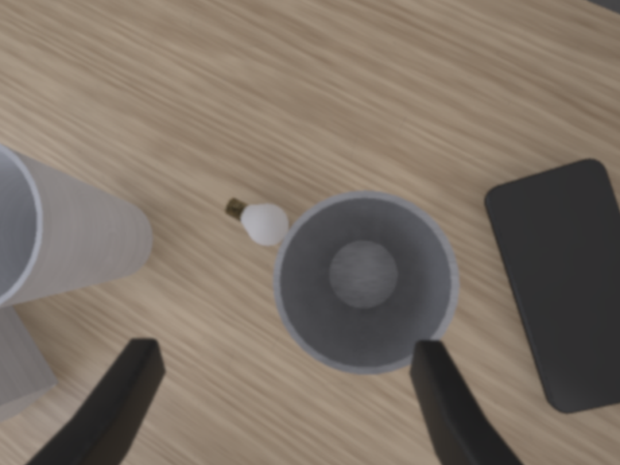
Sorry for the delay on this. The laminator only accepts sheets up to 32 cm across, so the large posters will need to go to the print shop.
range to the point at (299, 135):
27 cm
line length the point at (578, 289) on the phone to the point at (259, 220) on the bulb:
21 cm
